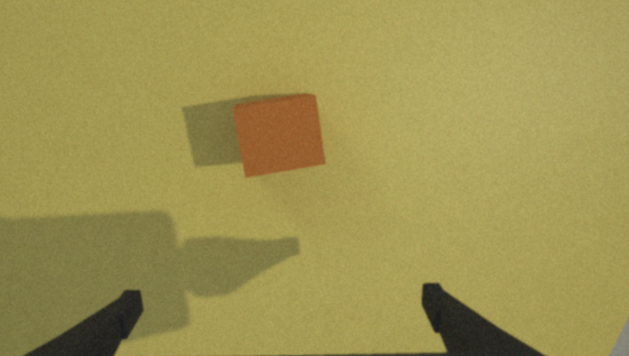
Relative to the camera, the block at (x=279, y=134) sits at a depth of 16.4 cm.
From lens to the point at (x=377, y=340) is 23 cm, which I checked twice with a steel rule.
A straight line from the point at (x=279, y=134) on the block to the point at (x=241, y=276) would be 8.3 cm long.
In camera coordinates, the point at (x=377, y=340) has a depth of 23 cm.
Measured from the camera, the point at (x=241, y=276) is 21.1 cm away.
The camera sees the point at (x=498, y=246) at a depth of 22.7 cm.
